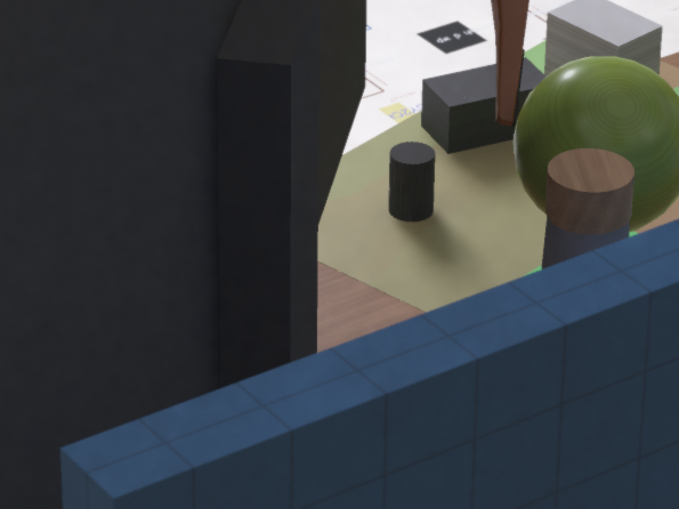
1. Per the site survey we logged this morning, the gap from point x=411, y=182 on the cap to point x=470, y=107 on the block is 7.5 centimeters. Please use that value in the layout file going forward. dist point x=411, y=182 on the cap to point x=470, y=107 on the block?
The straight-line distance between point x=411, y=182 on the cap and point x=470, y=107 on the block is 7.5 centimeters.
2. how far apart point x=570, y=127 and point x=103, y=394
The straight-line distance between point x=570, y=127 and point x=103, y=394 is 33.7 centimeters.
